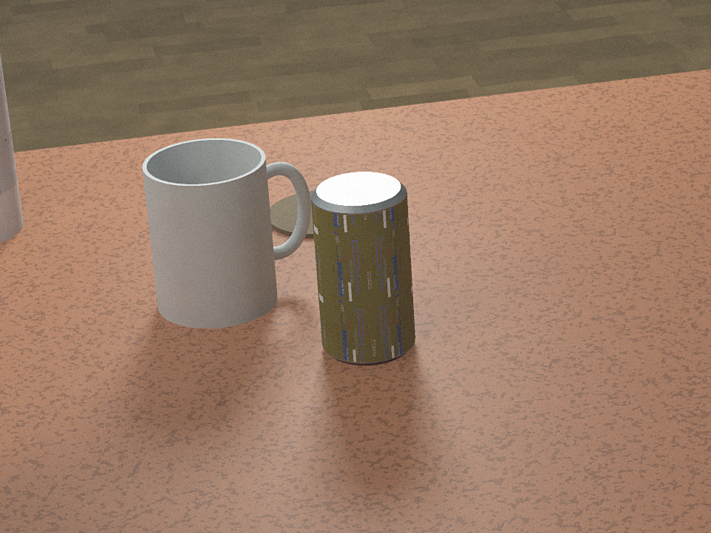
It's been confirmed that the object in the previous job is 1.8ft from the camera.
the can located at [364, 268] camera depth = 5ft
